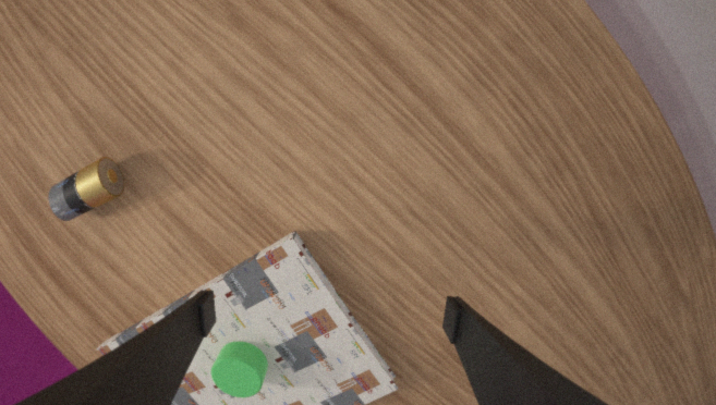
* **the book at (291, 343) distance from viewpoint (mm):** 263
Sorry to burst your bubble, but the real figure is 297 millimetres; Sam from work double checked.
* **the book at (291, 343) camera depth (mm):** 297
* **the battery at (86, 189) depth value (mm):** 247
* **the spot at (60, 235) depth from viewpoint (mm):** 290
